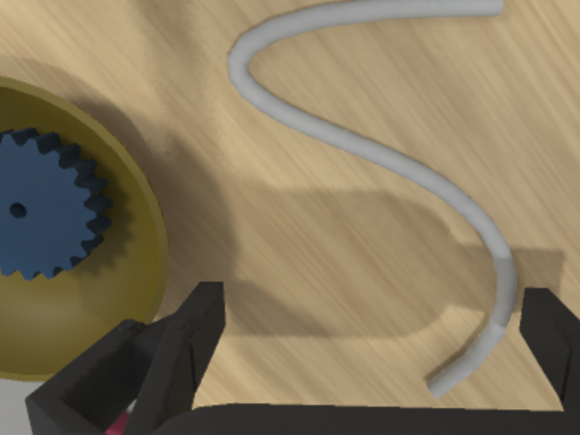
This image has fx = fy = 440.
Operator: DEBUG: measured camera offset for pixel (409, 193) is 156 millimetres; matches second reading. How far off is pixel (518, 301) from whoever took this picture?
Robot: 167 millimetres from the camera.
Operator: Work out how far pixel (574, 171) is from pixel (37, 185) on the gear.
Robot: Straight line: 181 millimetres.
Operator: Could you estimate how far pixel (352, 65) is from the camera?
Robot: The depth is 142 millimetres.
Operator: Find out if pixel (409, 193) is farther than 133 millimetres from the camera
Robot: yes
